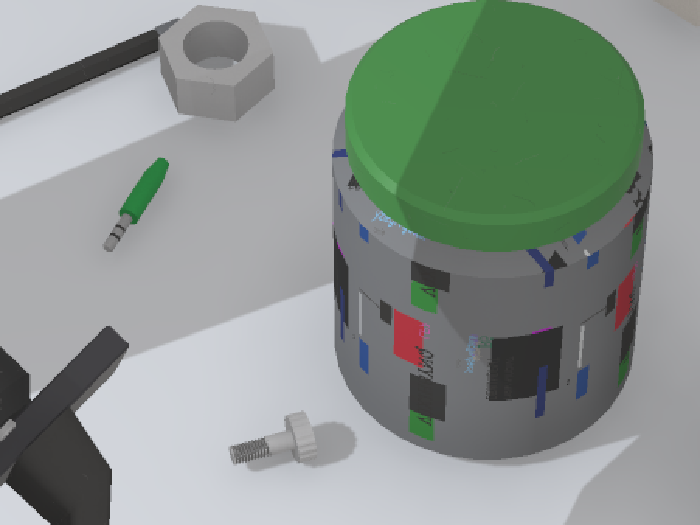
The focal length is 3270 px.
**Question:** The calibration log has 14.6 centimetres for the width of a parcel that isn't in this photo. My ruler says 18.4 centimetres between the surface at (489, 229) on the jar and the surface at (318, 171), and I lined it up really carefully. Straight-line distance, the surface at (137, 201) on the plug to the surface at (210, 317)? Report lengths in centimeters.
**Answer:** ~5.4 cm

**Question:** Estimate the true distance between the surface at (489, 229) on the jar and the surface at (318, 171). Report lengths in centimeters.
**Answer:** 18.4 cm

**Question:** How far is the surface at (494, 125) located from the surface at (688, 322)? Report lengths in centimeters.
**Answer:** ~14.6 cm

